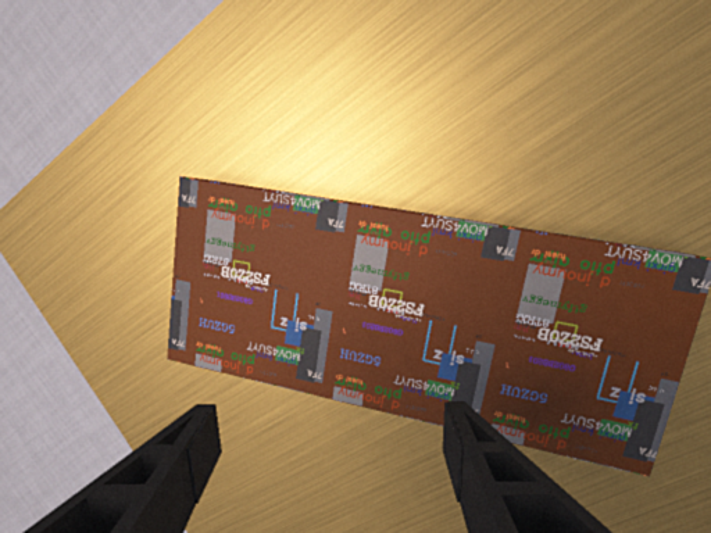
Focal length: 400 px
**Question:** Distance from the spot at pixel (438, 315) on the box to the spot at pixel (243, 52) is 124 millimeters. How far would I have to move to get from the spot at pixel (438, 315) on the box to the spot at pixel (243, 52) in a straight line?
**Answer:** 124 millimeters.

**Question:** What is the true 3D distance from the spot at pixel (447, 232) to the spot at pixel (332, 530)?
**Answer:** 143 millimeters.

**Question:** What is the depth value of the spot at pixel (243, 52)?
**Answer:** 153 millimeters.

